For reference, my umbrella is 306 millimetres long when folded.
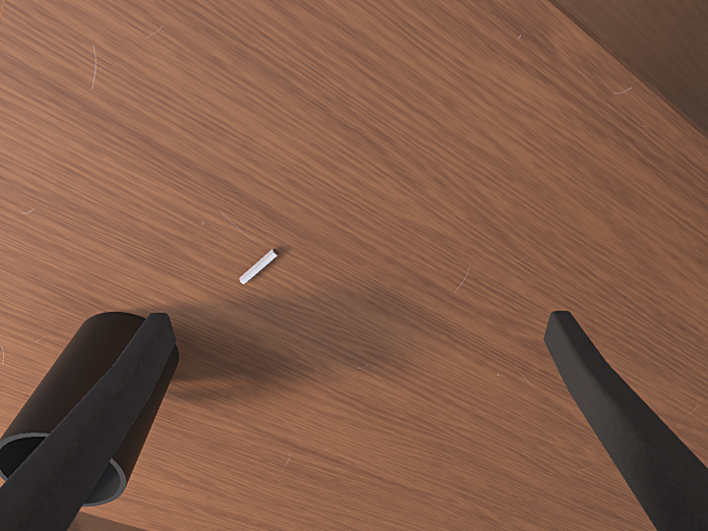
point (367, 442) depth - 389 millimetres.
